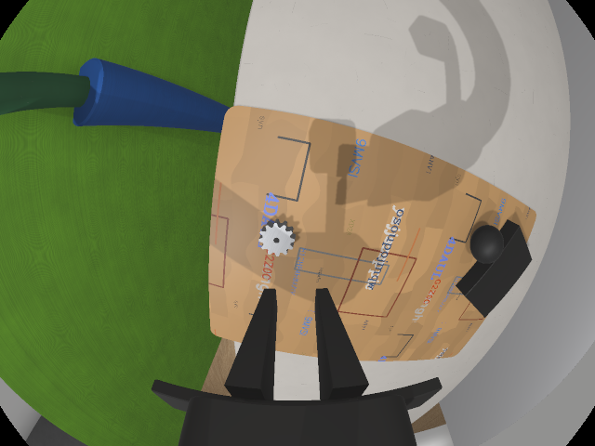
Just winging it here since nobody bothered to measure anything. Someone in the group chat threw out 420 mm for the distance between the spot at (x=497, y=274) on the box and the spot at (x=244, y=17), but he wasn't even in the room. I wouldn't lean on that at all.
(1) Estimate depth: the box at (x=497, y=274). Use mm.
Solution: 184 mm.
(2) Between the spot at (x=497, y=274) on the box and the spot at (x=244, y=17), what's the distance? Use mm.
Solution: 1024 mm.
